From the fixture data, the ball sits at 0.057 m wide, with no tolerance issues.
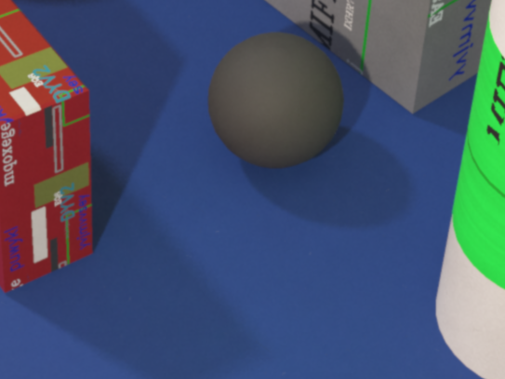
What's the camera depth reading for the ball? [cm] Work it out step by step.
Actual span ≈ 5.7 cm (your figure)
Endpoints: (208, 100), (343, 100)
Span in the image = 343 − 208 = 135 px
Focal length ≈ 1800 px
Distance from the camera = focal length × actual span ÷ span in the image = 1800 × 5.7 ÷ 135 = 76.0 cm
